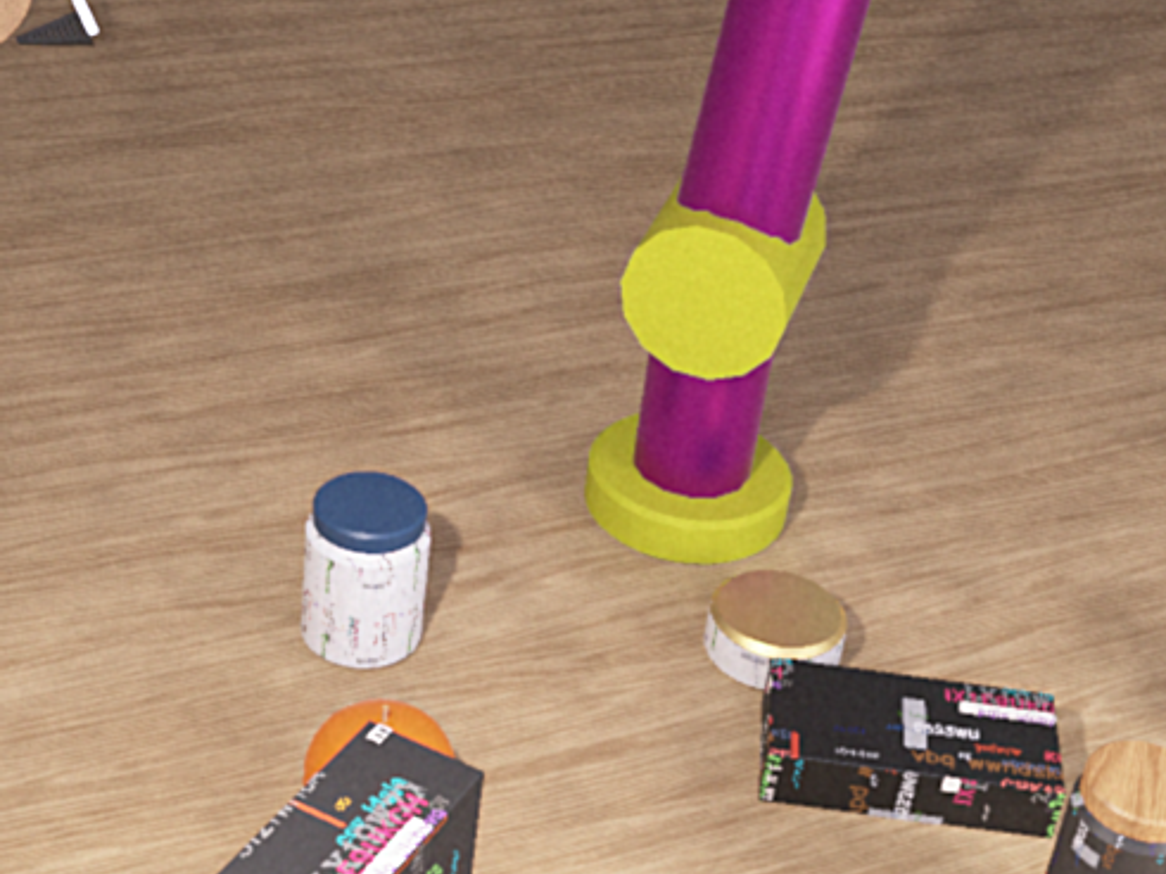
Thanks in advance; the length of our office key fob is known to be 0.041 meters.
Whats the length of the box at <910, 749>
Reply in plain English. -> Maybe 0.17 meters.
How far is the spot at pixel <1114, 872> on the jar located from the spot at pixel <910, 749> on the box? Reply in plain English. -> 0.19 meters or so.
